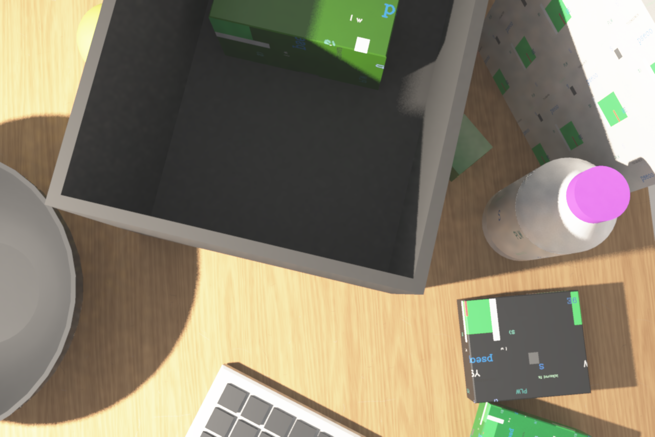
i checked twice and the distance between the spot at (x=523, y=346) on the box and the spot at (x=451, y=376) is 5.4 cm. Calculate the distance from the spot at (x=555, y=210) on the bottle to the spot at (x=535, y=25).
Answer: around 11 cm
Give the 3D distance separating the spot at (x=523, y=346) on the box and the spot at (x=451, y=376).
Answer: 5.4 cm
